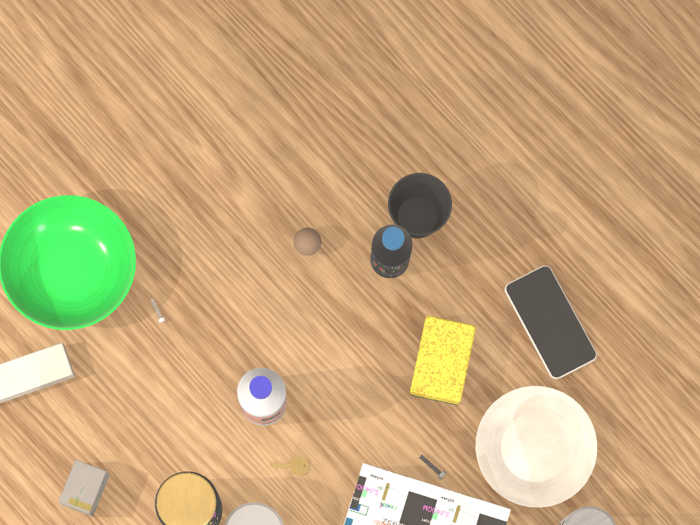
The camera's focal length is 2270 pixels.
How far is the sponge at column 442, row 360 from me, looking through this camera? 315 centimeters
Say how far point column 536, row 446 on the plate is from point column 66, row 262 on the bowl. 71 centimeters
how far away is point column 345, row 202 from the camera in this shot 323 centimeters
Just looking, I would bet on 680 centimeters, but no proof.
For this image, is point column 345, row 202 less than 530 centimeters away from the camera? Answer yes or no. yes
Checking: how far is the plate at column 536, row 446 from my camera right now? 316 centimeters
